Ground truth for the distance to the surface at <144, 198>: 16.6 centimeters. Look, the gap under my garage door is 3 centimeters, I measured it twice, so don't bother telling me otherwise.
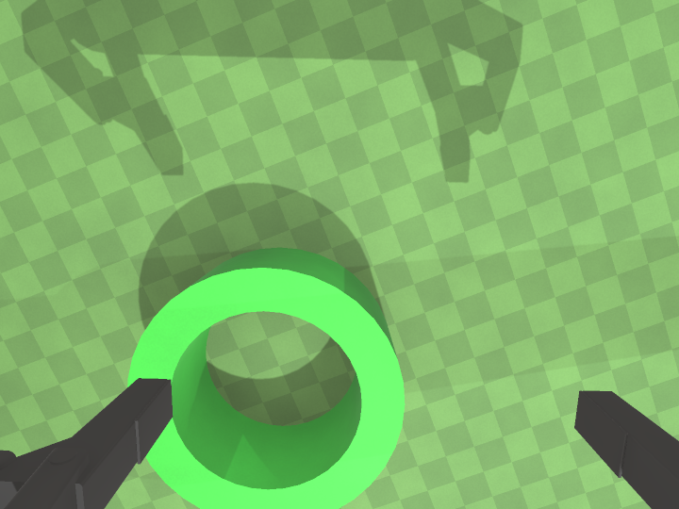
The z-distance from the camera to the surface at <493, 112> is 16 centimeters.
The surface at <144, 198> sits 16.6 centimeters from the camera.
